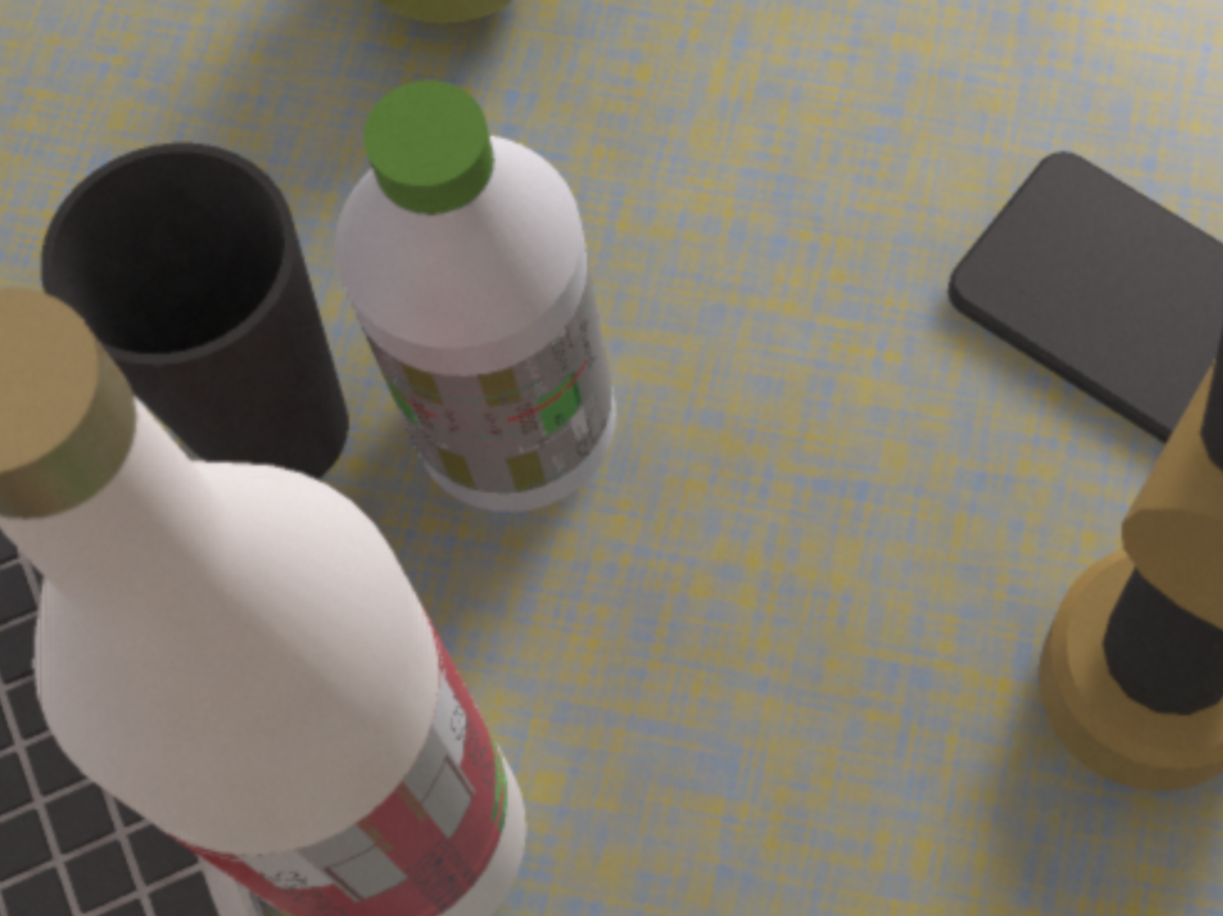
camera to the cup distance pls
547 millimetres
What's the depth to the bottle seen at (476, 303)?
471 millimetres
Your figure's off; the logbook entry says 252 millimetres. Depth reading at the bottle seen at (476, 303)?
252 millimetres
